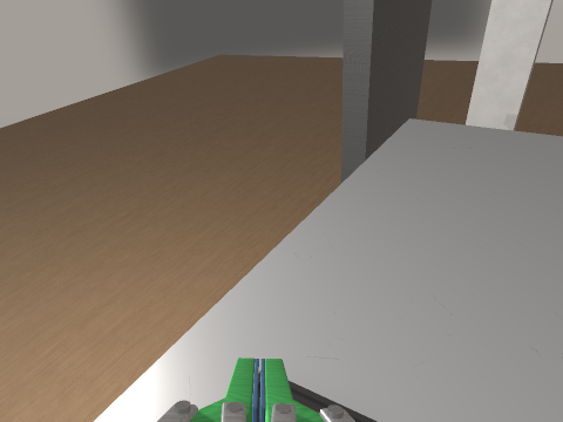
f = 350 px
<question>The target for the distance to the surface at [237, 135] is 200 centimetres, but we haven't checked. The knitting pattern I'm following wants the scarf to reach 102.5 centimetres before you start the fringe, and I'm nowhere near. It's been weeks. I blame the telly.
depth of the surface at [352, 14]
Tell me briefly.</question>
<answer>Roughly 147.5 centimetres from the viewpoint.</answer>
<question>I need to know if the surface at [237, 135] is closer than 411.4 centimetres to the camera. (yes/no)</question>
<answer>Yes</answer>
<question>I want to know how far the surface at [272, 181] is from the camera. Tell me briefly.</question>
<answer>Looks like 216.6 centimetres.</answer>
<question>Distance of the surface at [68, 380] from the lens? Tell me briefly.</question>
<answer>Around 115 centimetres.</answer>
